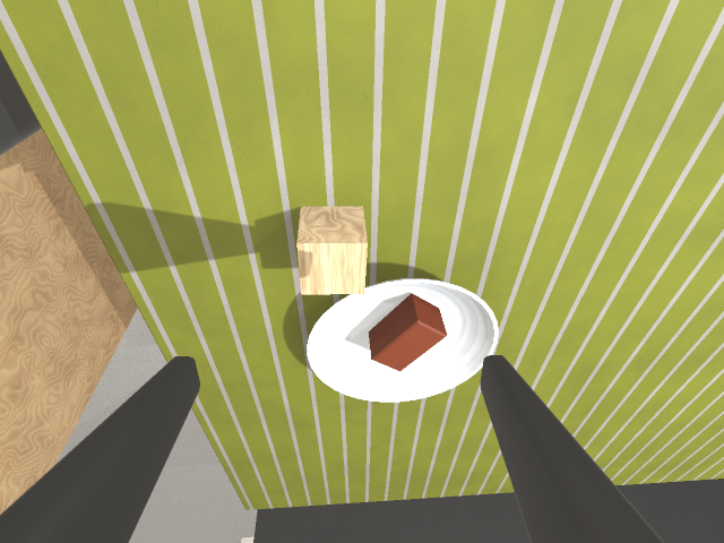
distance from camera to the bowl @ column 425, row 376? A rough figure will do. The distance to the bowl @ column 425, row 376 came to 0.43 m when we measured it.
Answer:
0.43 m
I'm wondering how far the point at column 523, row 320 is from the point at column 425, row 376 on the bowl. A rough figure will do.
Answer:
0.12 m
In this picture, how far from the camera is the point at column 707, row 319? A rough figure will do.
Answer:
0.43 m
